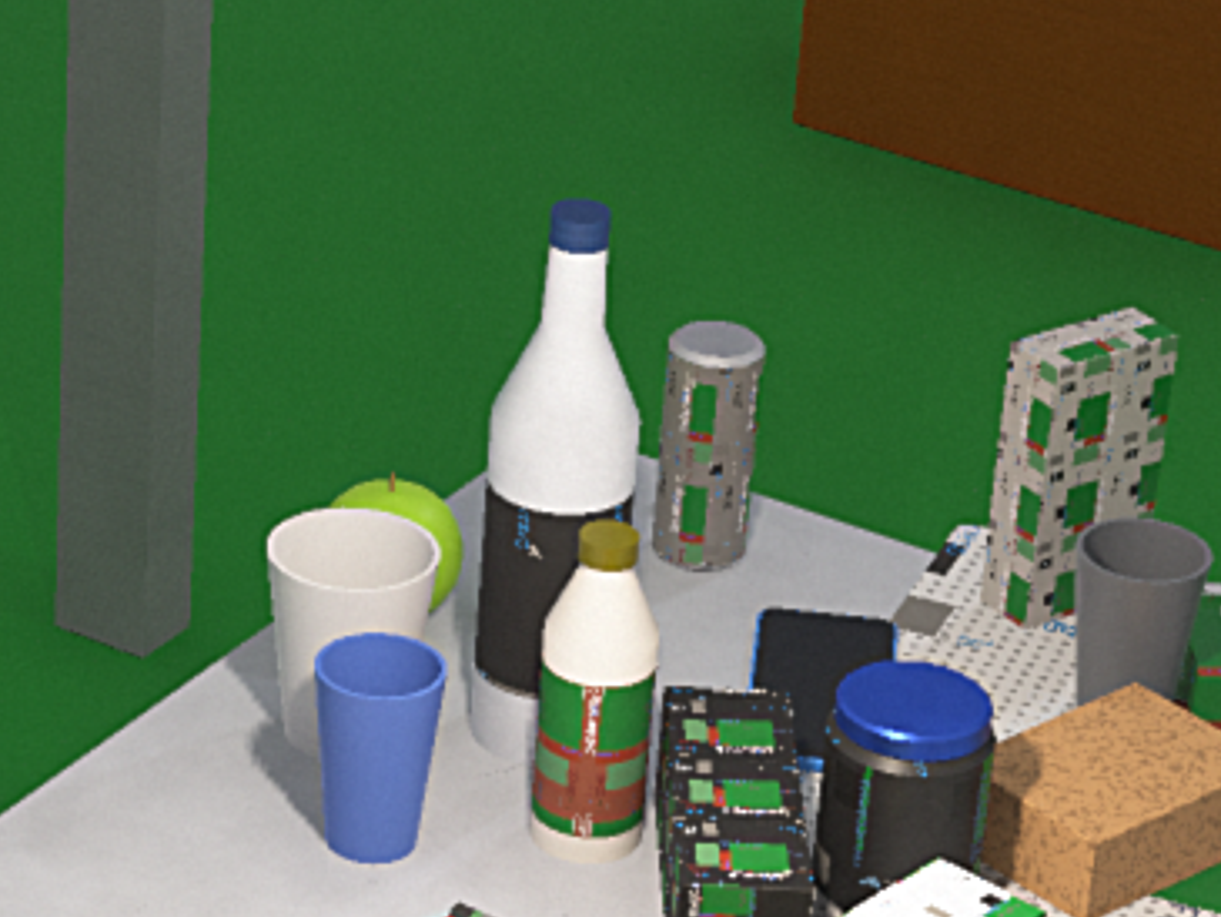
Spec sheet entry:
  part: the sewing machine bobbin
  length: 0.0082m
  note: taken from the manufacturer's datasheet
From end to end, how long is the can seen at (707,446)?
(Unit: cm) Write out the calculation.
Depth ≈ 287.0 cm
Edge pixels: (696, 571), (718, 324)
Apparent size = √((718 - 696)² + (571 - 324)²) = 248 px
Focal length ≈ 5190 px
Physical size = depth · apparent size / focal length = 287.0 · 248 / 5190 = 13.7 cm
